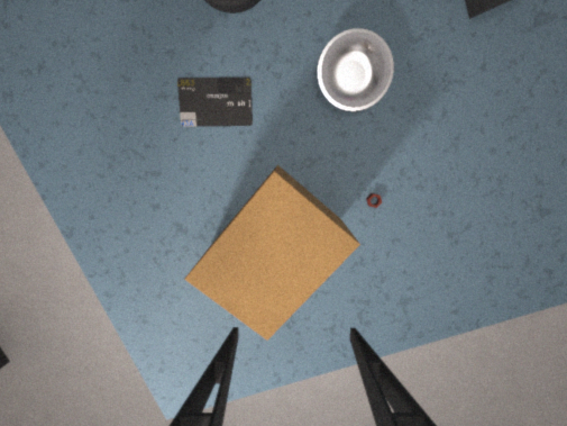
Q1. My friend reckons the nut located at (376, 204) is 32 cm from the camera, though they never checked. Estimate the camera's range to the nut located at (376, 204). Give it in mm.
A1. 348 millimetres

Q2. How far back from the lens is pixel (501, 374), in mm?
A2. 1476 millimetres

